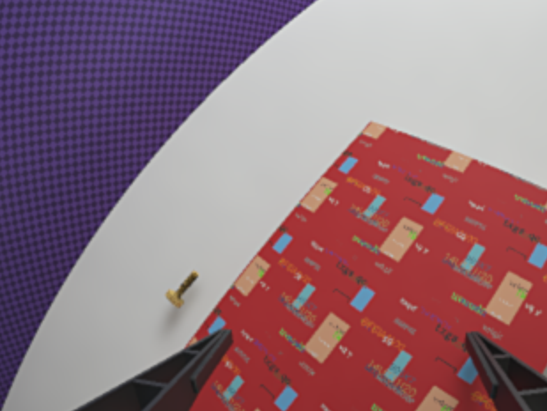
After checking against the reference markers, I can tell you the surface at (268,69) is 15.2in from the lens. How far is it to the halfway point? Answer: 7.6in.
